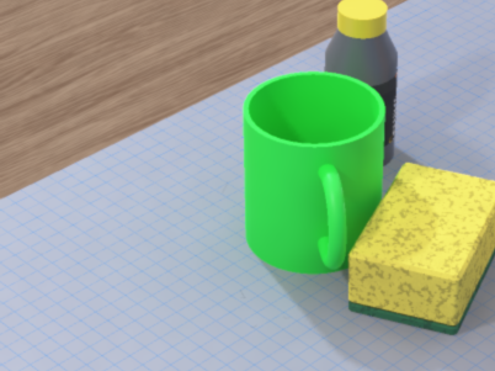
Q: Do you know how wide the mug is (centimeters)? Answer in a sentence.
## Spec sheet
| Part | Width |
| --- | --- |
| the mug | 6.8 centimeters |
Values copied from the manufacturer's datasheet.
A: The physical width of the mug comes out to 6.8 centimeters.
